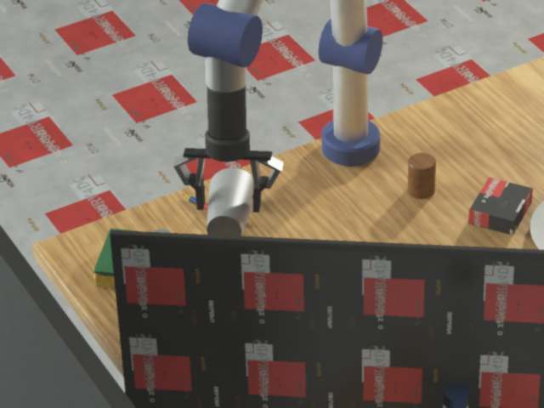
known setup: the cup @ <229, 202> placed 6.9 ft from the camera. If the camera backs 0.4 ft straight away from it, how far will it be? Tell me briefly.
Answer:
That would be 7.3 ft.
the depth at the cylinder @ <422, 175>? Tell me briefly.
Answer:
Measured from the camera, the cylinder @ <422, 175> is 7.6 ft away.
